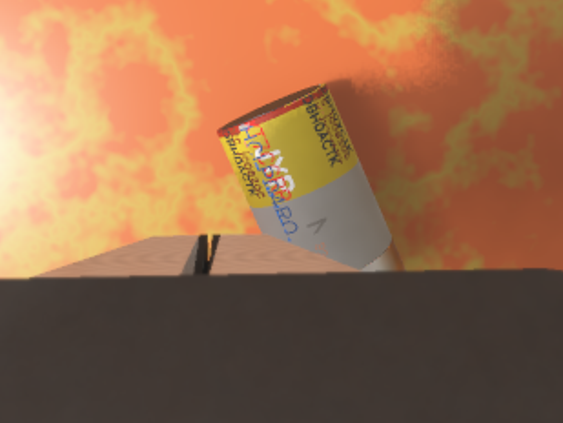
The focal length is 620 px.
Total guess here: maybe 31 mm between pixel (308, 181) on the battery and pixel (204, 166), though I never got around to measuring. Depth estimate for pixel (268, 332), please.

~34 mm.

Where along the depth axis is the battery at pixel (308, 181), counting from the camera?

~157 mm.

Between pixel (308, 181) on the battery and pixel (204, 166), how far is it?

~42 mm.

